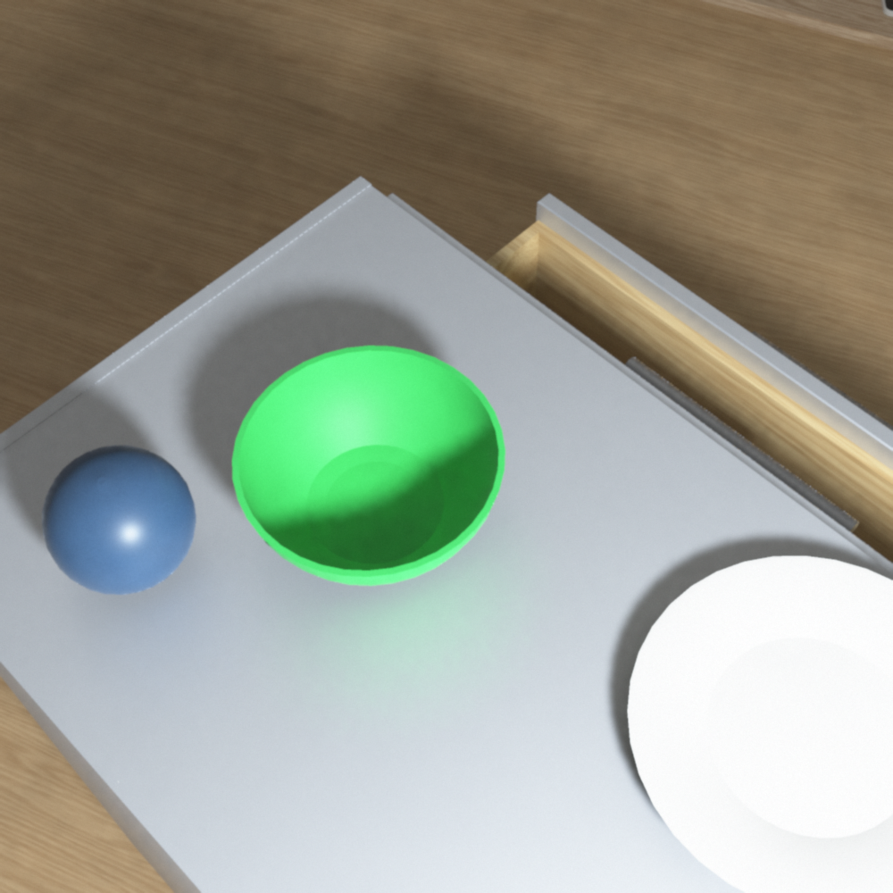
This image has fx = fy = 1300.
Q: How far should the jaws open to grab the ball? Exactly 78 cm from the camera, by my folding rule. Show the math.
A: Distance ≈ 78.0 cm (your figure)
Endpoints: (64, 573), (172, 466)
Size in pixels = √((172 - 64)² + (573 - 466)²) = 152 px
Real size = distance · size in pixels / focal length = 78.0 · 152 / 1300 = 9.1 cm
